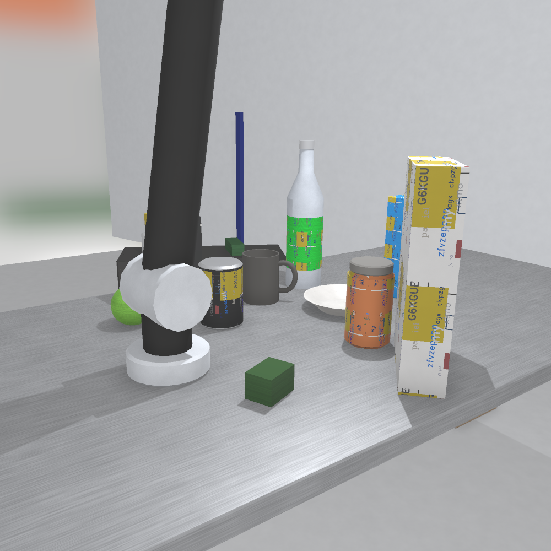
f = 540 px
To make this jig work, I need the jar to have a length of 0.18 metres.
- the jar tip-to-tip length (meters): 0.141
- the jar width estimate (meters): 0.069
